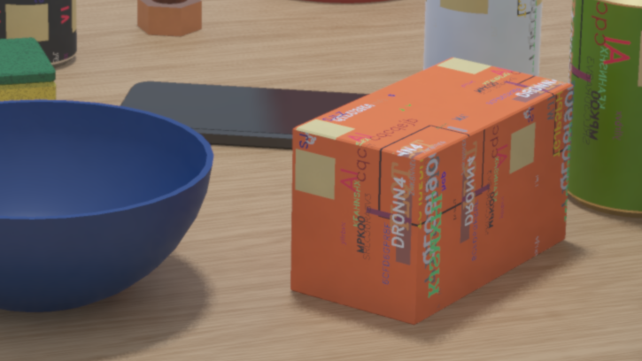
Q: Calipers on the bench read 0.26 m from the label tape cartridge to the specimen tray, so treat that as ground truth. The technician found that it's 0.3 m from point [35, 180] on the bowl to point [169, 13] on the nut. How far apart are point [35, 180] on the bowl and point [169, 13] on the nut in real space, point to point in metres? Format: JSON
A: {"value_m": 0.3}
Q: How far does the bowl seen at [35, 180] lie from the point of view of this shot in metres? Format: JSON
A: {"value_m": 1.3}
